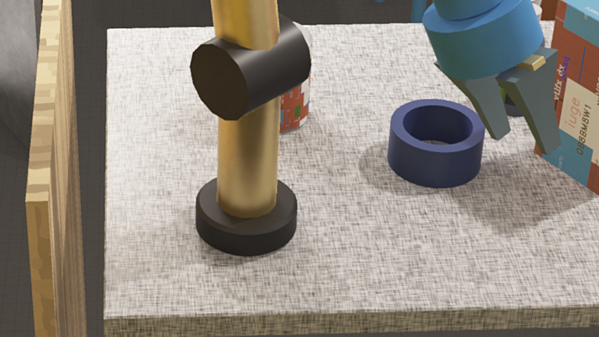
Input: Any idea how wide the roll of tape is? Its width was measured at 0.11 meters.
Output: 0.11 meters
